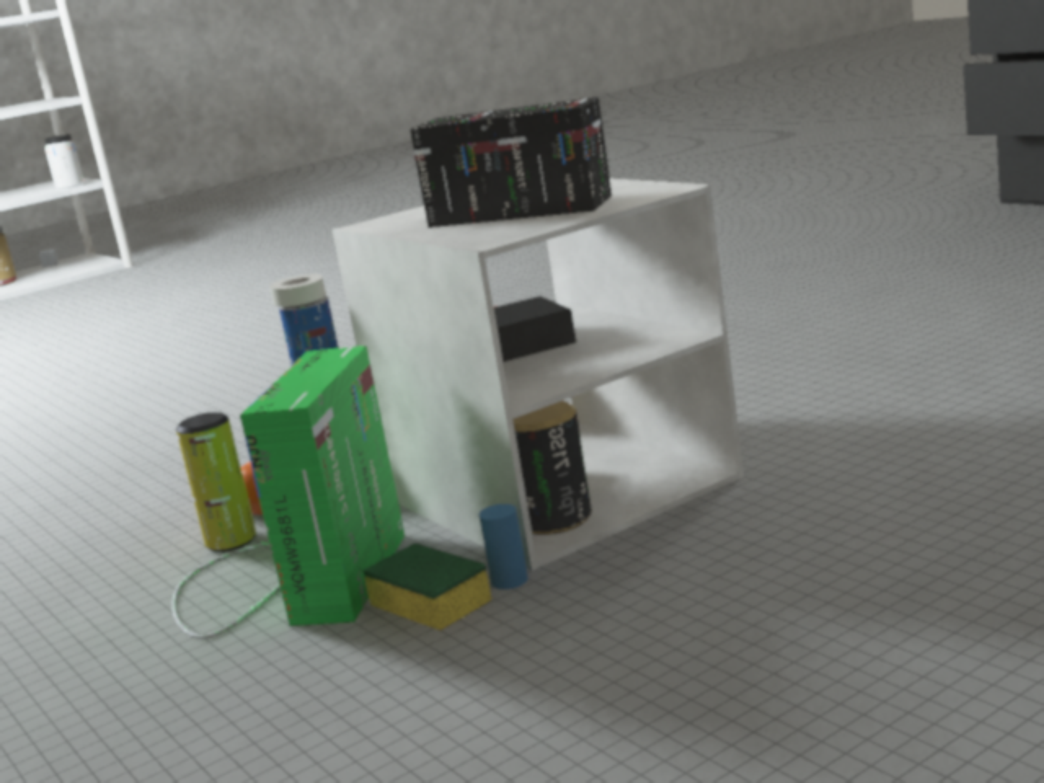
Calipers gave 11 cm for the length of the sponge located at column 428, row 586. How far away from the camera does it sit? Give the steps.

True span = 11.0 cm (your figure)
Edges: (366, 568), (485, 604)
Apparent span = √((485 − 366)² + (604 − 568)²) = 124 px
Focal length ≈ 1320 px
Depth = focal length × true span ÷ apparent span = 1320 × 11.0 ÷ 124 = 117.1 cm
